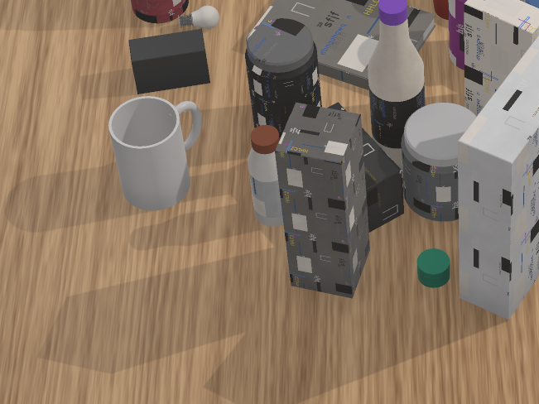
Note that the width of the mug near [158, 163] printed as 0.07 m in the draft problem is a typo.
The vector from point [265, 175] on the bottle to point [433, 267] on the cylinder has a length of 0.2 m.
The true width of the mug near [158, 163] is 0.08 m.
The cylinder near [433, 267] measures 0.03 m across.
